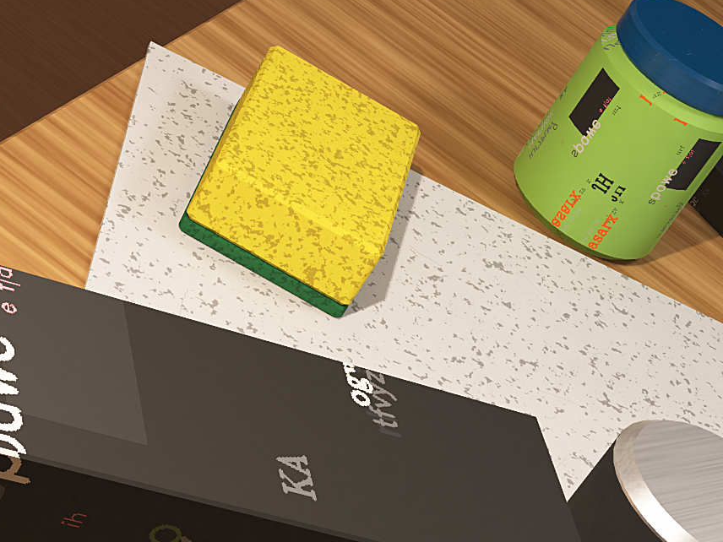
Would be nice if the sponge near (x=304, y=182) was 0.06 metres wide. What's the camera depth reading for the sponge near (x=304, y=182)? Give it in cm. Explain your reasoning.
Real size ≈ 7.3 cm
Edge pixels: (222, 134), (390, 229)
Apparent size = √((390 - 222)² + (229 - 134)²) = 193 px
Focal length ≈ 2300 px
Distance = focal length · real size / apparent size = 2300 · 7.3 / 193 = 87.0 cm
